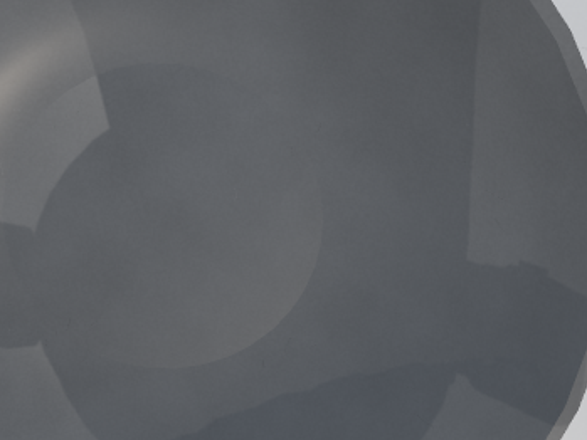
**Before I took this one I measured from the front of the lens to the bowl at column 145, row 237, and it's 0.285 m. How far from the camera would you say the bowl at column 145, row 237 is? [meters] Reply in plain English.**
The depth is 0.285 m.

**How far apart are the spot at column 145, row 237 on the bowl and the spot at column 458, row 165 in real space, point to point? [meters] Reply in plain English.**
It comes to 0.1 m.

